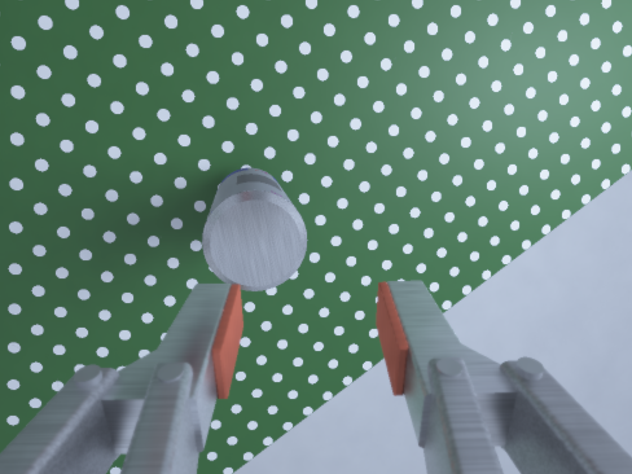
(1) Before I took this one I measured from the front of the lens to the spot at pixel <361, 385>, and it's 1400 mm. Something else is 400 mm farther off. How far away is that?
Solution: 1800 mm
